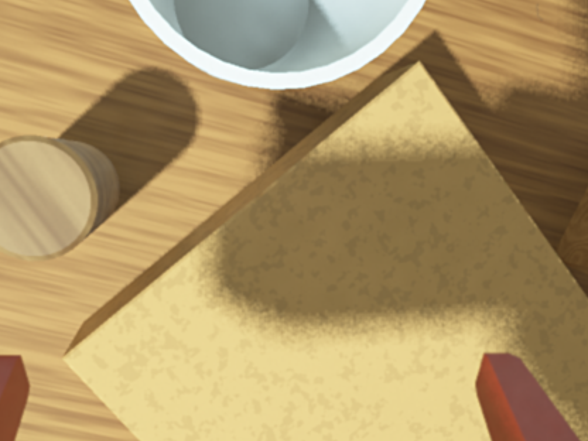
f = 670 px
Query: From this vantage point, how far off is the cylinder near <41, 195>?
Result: 15.9 cm
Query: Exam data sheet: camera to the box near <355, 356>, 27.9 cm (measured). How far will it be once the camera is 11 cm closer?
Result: 16.9 cm
